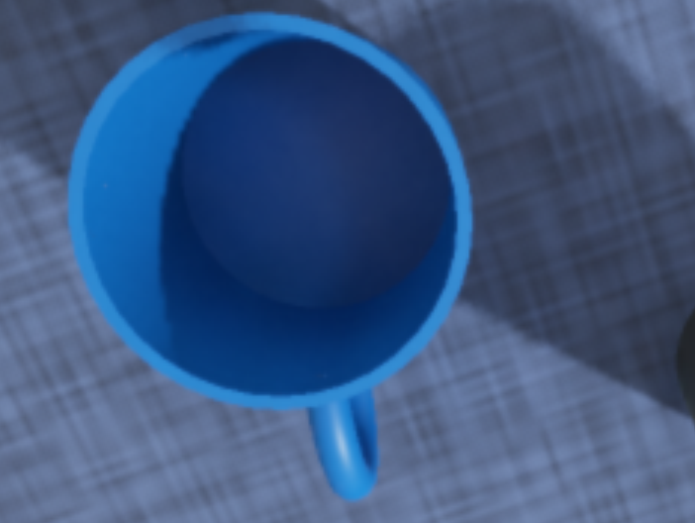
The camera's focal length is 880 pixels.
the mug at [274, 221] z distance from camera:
256 mm
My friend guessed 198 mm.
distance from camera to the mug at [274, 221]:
256 mm
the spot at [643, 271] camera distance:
252 mm
